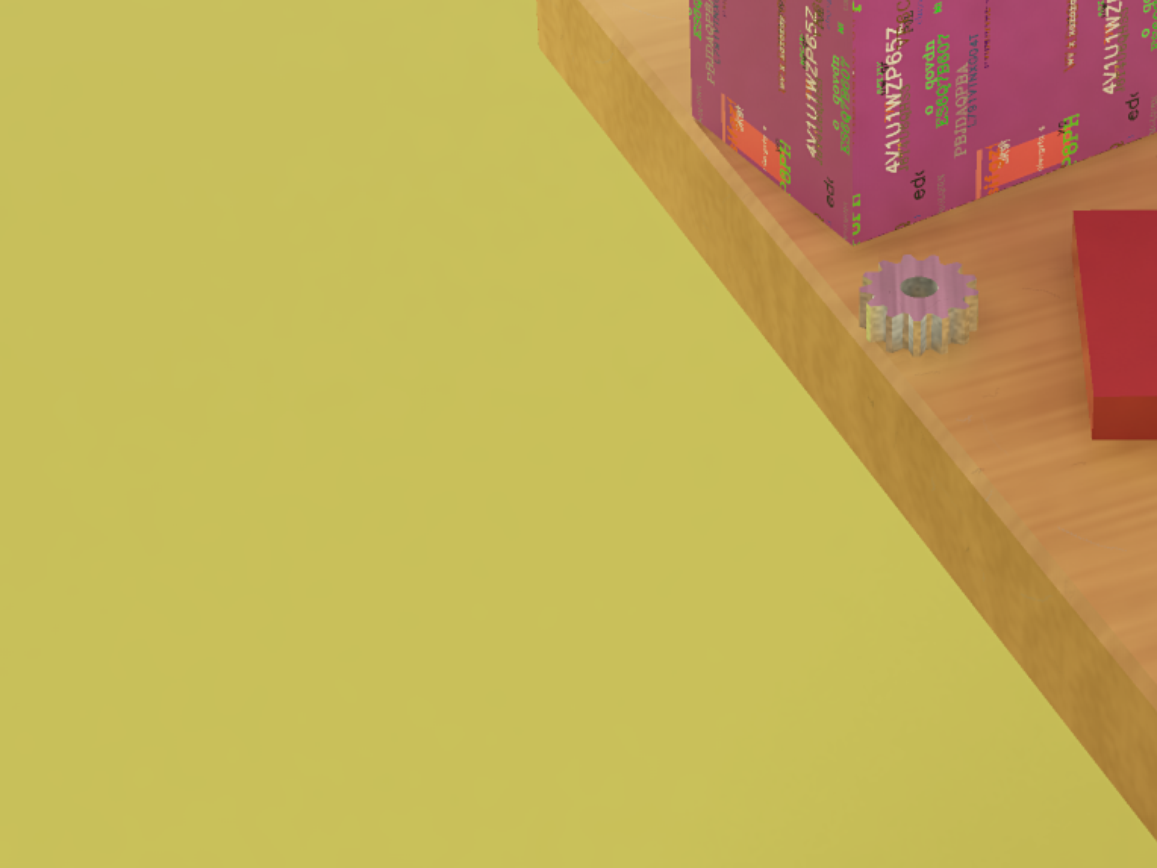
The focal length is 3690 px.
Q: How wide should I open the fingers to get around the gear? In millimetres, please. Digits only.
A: 22
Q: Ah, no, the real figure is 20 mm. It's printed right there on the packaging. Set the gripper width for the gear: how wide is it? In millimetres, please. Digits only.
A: 20
